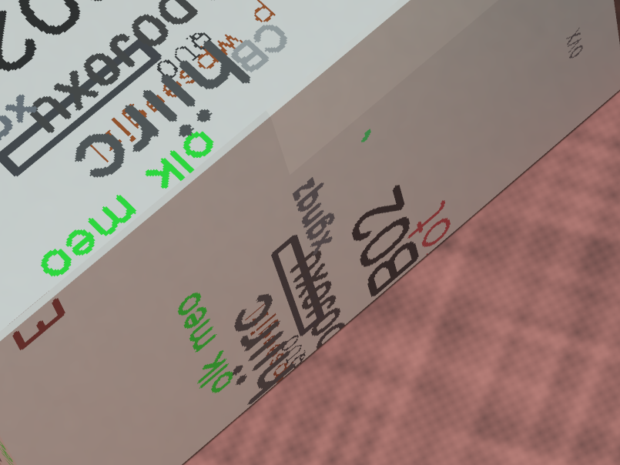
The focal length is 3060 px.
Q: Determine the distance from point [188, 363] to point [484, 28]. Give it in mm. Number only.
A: 71
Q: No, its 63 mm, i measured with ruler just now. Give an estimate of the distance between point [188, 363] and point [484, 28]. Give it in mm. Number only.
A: 63
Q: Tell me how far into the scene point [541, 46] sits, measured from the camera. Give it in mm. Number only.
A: 444
